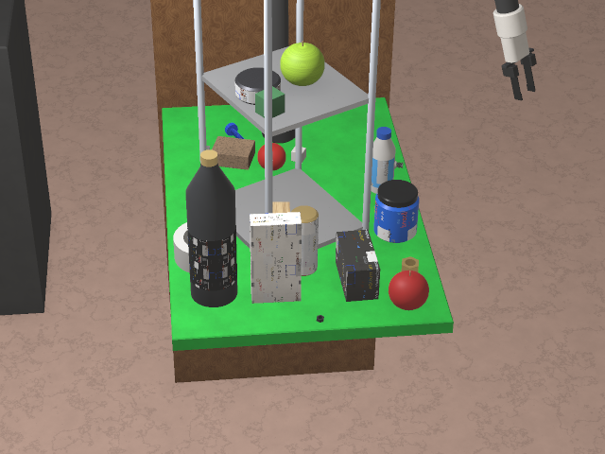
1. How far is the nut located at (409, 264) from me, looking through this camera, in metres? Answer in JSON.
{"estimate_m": 2.55}
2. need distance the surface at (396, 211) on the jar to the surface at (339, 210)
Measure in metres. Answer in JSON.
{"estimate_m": 0.16}
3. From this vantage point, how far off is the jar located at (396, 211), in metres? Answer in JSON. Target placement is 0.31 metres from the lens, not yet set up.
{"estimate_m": 2.56}
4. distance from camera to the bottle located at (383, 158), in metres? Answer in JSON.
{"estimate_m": 2.69}
